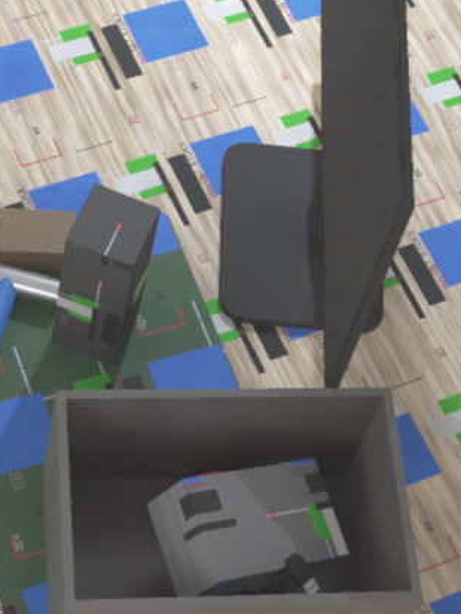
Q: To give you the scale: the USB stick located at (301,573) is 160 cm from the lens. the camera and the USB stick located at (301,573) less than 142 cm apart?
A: nope
